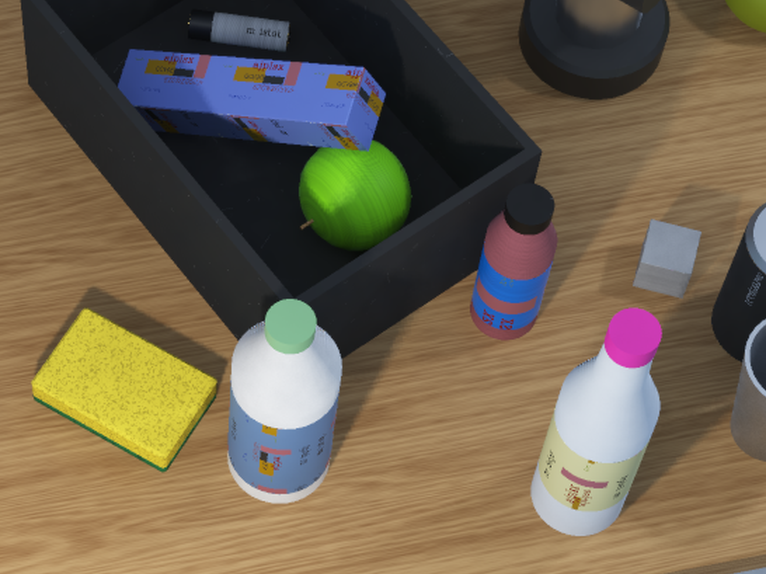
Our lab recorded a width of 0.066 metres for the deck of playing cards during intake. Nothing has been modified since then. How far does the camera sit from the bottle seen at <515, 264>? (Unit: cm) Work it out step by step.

Physical span ≈ 4.4 cm
Edges: (481, 253), (549, 270)
Span in pixels = sqrt((549 - 481)^2 + (270 - 253)^2) = 70 px
Focal length ≈ 2540 px
Depth = focal length * physical span / span in pixels = 2540 * 4.4 / 70 = 159.7 cm
